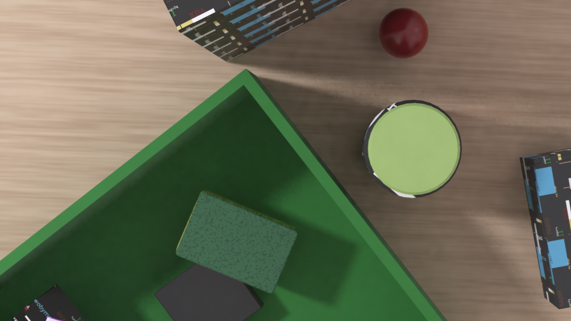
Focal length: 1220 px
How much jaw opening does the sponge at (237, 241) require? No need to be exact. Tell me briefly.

6 cm wide.

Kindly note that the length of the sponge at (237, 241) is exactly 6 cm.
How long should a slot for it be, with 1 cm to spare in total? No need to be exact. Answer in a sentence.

That comes to 7 cm.

